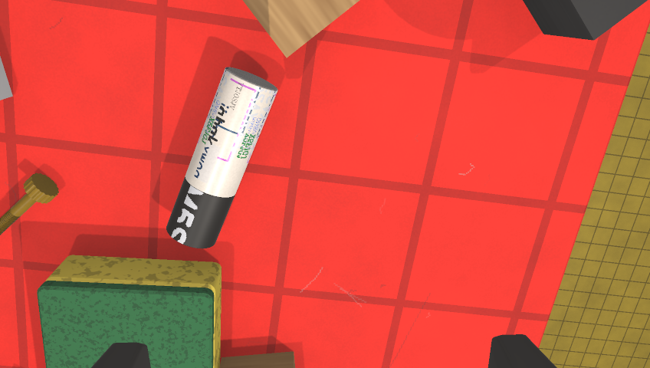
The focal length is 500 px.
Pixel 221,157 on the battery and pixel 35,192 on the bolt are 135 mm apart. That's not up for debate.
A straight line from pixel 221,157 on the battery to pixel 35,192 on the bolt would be 135 mm long.
